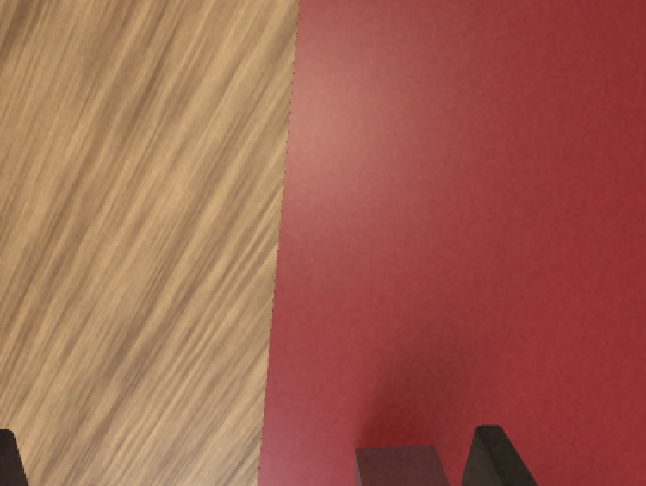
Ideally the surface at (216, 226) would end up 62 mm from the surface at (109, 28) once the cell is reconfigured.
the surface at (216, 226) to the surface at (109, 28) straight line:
59 mm
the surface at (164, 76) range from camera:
151 mm
